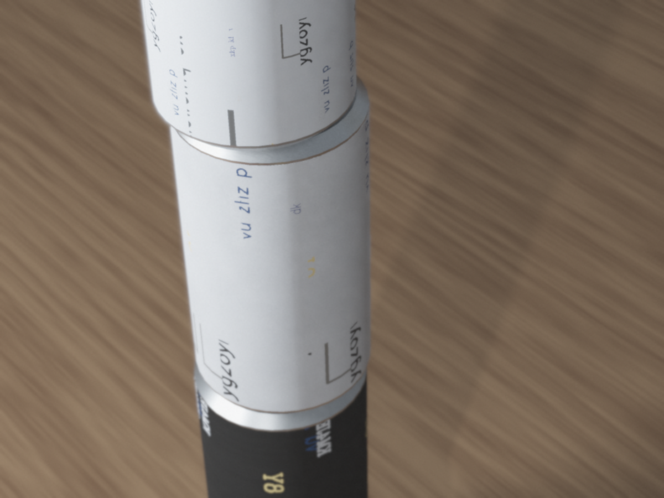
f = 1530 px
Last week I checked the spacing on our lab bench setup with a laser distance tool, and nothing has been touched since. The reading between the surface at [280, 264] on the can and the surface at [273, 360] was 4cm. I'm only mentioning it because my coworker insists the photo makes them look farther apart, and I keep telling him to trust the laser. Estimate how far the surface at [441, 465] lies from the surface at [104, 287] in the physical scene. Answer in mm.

211 mm

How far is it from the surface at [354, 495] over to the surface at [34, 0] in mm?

583 mm

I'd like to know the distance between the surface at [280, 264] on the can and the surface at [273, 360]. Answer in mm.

40 mm

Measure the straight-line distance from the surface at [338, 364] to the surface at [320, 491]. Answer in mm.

57 mm

